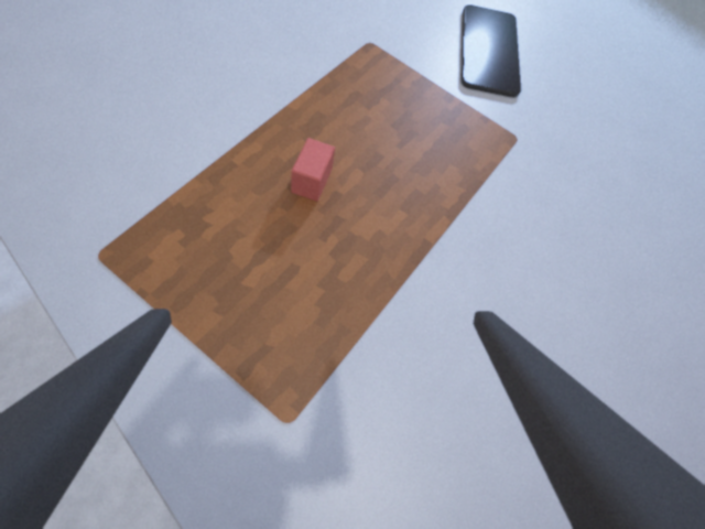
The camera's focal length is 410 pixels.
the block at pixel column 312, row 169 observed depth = 13.9in
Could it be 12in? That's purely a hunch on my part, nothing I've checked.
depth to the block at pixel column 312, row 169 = 13.9in
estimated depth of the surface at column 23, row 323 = 39.8in
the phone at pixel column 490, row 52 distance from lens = 19.3in
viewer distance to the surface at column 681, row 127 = 19.3in
